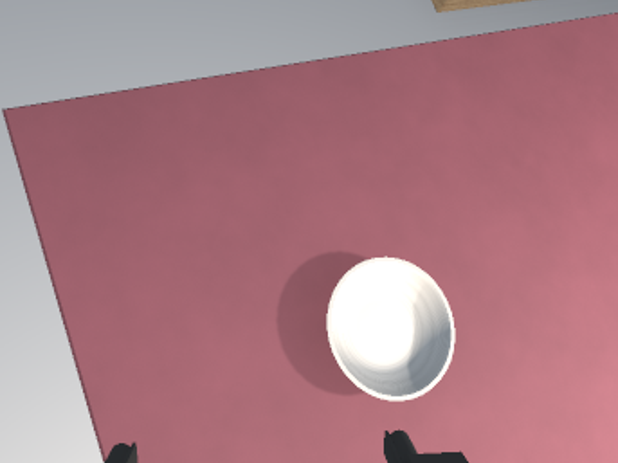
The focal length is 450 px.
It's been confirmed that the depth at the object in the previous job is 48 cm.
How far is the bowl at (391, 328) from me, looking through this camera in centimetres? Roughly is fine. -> 32 cm
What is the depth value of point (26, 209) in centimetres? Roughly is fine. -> 82 cm
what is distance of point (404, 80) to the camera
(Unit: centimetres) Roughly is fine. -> 40 cm
